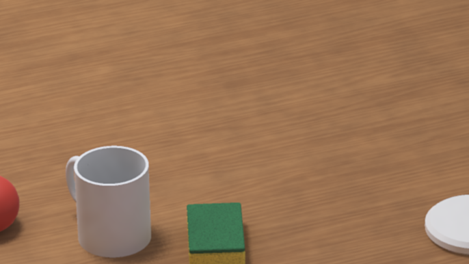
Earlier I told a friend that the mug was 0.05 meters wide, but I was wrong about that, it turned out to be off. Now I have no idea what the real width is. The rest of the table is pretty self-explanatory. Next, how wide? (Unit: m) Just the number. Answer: 0.09
